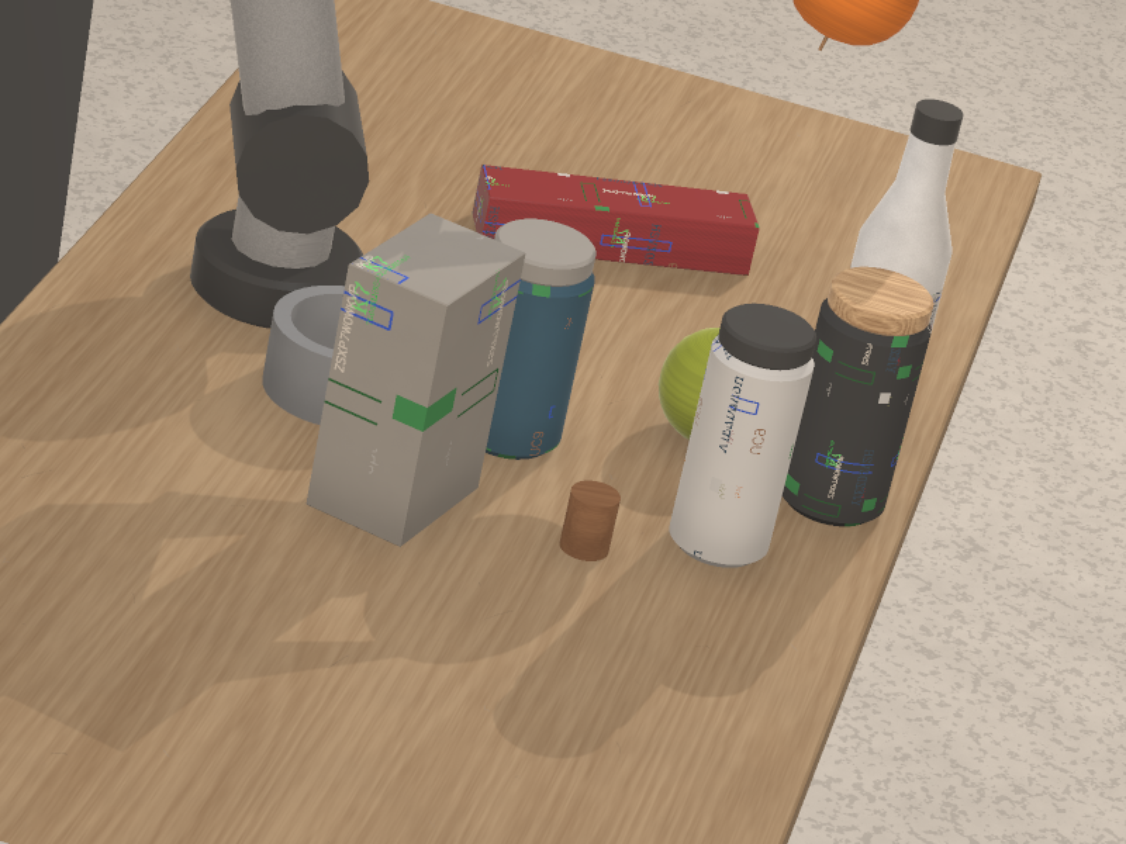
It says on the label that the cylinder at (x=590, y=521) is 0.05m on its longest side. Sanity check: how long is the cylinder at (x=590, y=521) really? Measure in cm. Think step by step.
Physical span: about 5.0 cm (your figure)
No estimate is needed, so the answer is 5.0 cm.
